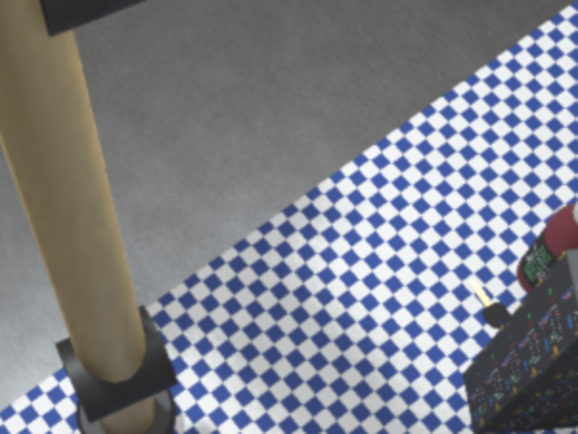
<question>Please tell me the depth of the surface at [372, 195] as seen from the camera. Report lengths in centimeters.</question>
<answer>108</answer>
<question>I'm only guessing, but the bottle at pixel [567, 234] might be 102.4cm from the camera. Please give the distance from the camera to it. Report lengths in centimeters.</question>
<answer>94.7</answer>
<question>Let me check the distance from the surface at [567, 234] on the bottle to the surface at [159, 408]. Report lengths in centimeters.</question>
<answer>36.2</answer>
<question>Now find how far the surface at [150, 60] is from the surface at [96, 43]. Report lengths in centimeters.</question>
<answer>9.6</answer>
